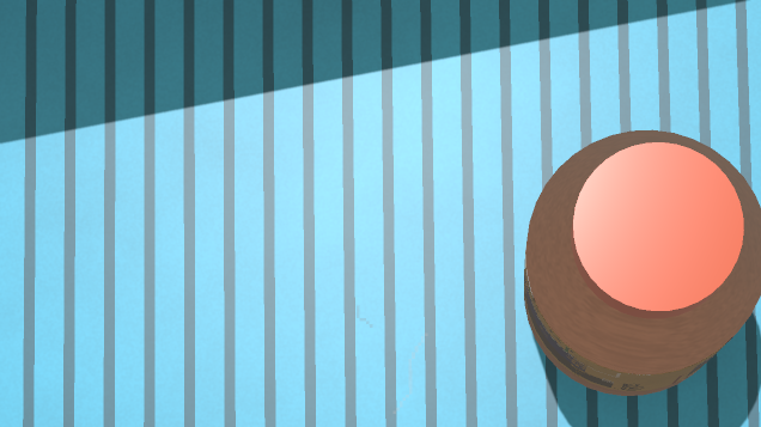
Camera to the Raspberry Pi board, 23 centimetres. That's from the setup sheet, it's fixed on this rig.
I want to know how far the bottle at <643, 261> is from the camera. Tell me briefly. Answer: About 39.4 centimetres from the camera.
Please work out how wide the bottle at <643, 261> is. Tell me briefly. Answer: 4.5 centimetres, roughly.
